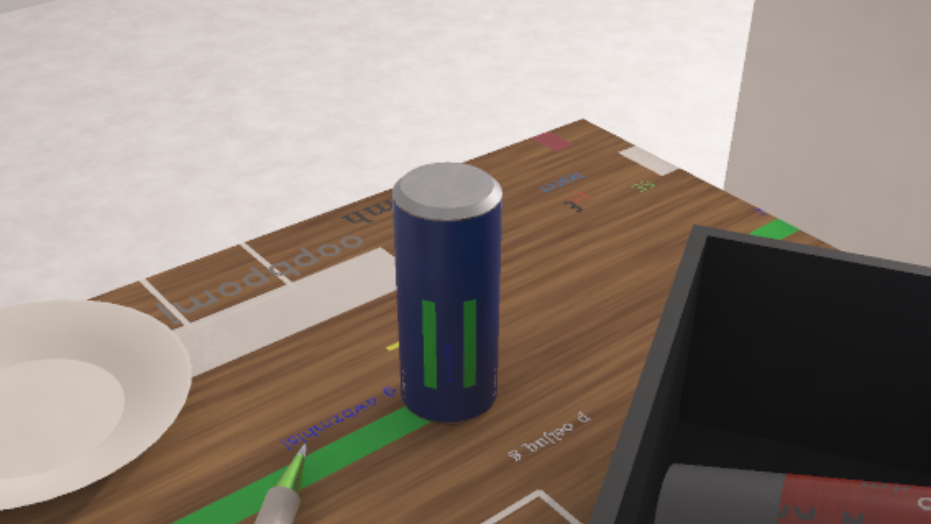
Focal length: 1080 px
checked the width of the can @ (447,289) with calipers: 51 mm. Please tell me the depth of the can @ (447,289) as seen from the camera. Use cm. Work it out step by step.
Real span = 5.1 cm, as given
Edge pixels: (396, 293), (498, 293)
Span in pixels = 498 - 396 = 102 px
Distance from the camera = focal length * real span / span in pixels = 1080 * 5.1 / 102 = 54.0 cm
